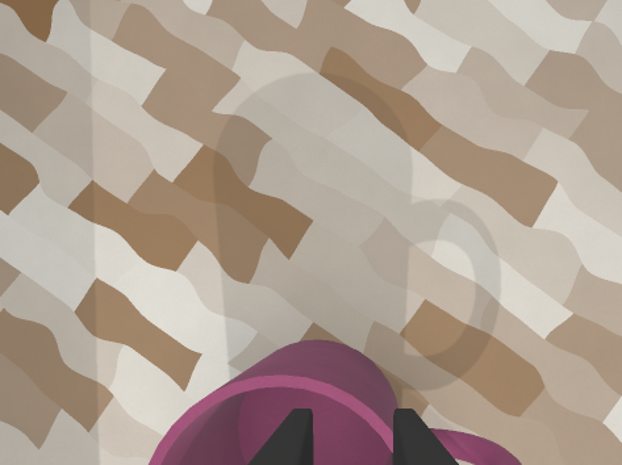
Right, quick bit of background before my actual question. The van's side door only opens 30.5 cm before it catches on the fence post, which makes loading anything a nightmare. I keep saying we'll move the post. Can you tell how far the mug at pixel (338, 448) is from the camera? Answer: The distance from the camera to the mug at pixel (338, 448) is 20.6 cm.
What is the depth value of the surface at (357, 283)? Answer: The camera depth at the surface at (357, 283) is 21.7 cm.
